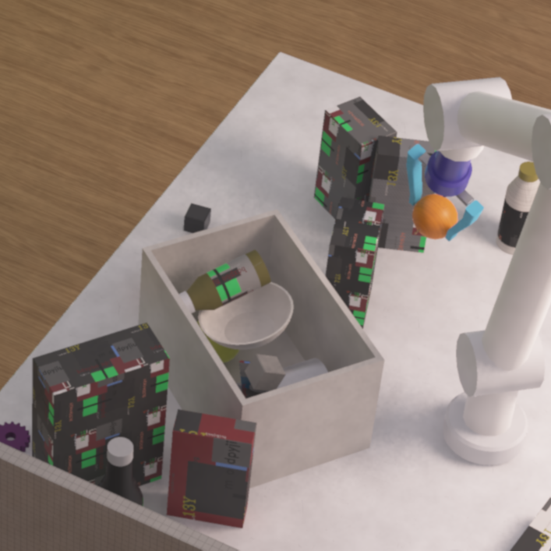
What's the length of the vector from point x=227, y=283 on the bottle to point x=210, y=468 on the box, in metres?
0.28
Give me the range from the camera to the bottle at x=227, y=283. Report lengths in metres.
2.8
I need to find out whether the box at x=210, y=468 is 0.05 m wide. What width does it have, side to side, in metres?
0.1
